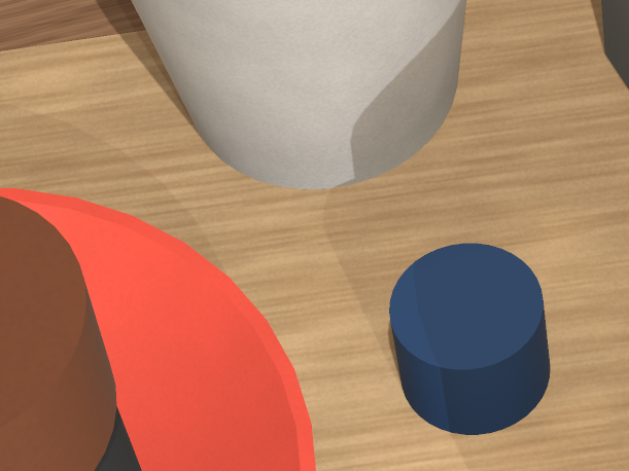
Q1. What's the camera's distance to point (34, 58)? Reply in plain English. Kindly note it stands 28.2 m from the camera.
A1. That 28.2 m doesn't fit this picture. I'd estimate 28.2 inches.

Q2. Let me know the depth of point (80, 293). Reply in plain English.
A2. Somewhere near 11.8 inches.

